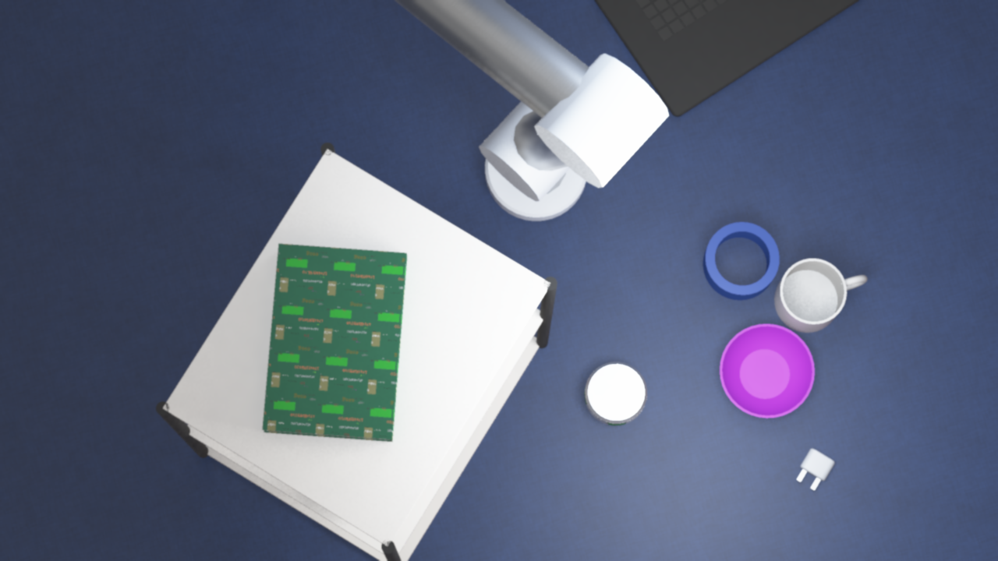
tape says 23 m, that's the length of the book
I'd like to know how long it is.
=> I think there's been a mix-up: it looks like 23 centimeters, not 23 m.
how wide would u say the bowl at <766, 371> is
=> 13 centimeters.
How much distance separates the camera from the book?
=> 341 centimeters.
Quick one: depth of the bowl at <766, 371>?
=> 394 centimeters.
